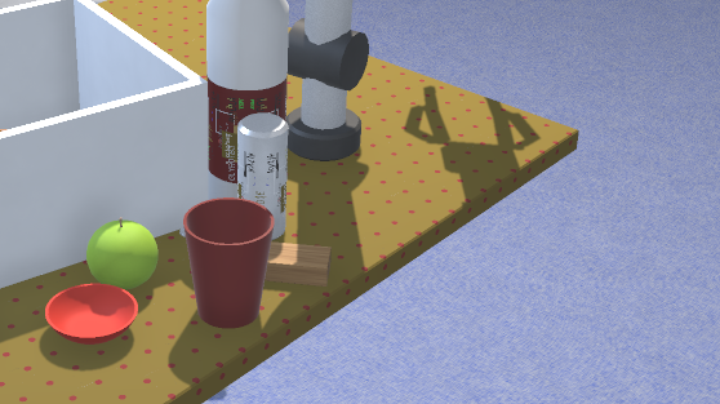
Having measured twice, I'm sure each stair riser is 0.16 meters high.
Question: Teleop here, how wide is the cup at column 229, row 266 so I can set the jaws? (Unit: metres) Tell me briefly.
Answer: About 0.08 meters across.

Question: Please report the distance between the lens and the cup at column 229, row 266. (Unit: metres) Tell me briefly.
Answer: 1.26 meters or so.

